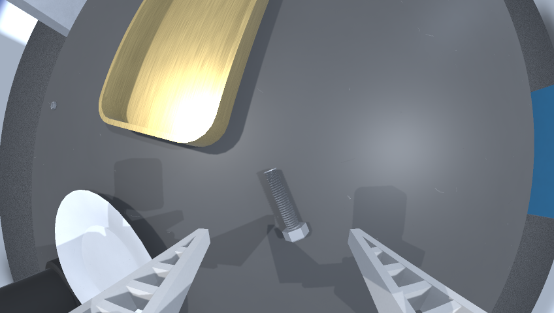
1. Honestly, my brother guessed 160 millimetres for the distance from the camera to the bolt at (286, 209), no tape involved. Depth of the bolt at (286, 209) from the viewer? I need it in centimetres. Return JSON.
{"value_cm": 14.1}
